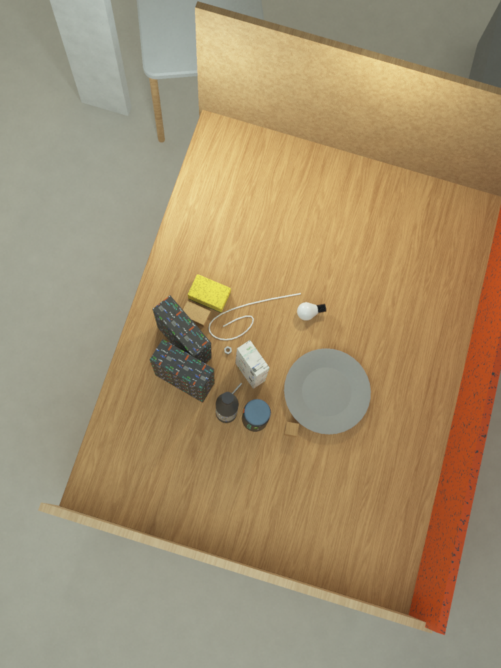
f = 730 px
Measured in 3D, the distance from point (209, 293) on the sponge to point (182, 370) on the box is 0.31 meters.
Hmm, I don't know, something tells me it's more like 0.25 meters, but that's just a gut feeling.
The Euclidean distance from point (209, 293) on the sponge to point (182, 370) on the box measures 0.31 meters.
